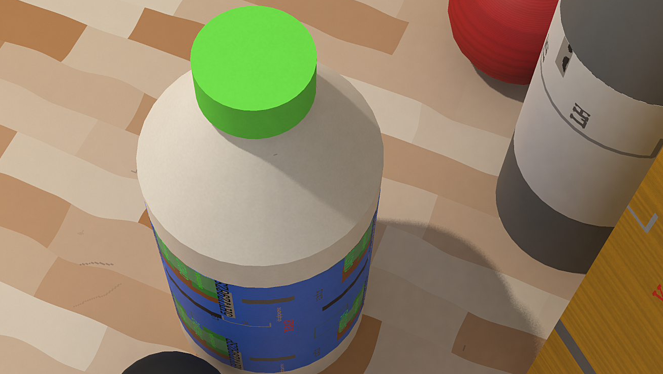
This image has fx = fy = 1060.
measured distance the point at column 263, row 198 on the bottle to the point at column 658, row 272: 9.6 centimetres
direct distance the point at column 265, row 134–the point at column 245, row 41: 2.2 centimetres
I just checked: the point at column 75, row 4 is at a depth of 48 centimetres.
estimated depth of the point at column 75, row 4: 48 centimetres
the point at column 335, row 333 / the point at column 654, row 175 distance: 15.8 centimetres
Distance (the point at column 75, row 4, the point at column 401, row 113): 15.6 centimetres
